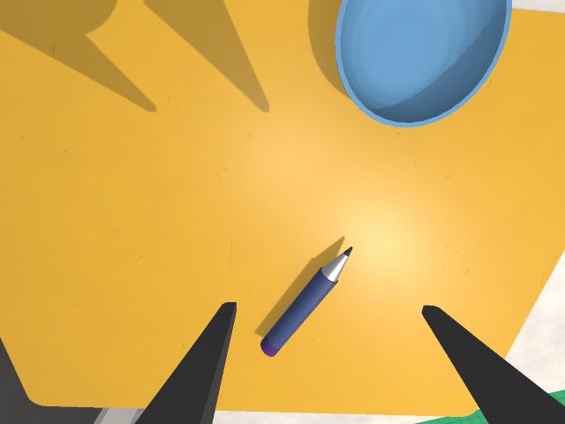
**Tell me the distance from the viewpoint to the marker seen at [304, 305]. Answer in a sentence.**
In camera coordinates, the marker seen at [304, 305] has a depth of 21 cm.

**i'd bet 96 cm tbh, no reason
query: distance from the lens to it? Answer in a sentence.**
The depth of the marker seen at [304, 305] is 21 cm.

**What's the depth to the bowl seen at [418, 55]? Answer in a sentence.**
The scene depth at the bowl seen at [418, 55] is 16 cm.

